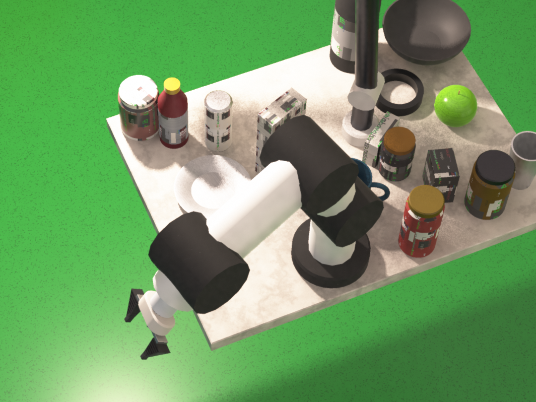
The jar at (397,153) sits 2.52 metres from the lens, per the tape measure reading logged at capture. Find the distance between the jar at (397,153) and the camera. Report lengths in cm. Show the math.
Distance: about 252.0 cm (from the question)
Answer: 252.0 cm
